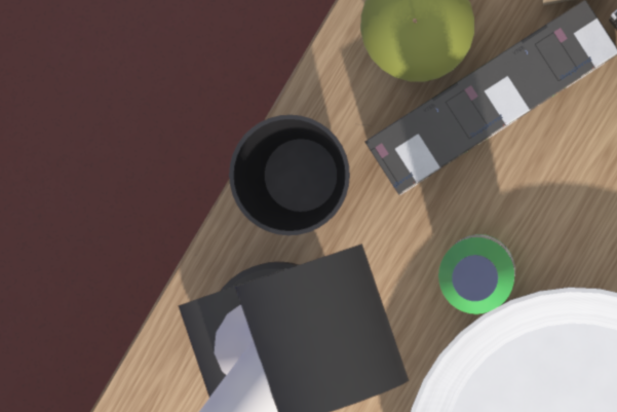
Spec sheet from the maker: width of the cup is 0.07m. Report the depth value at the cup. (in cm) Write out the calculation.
Real size = 7.0 cm, as given
Edge pixels: (229, 175), (349, 175)
Size in the image = 349 - 229 = 120 px
Focal length ≈ 2430 px
Distance = focal length * real size / size in the image = 2430 * 7.0 / 120 = 141.8 cm
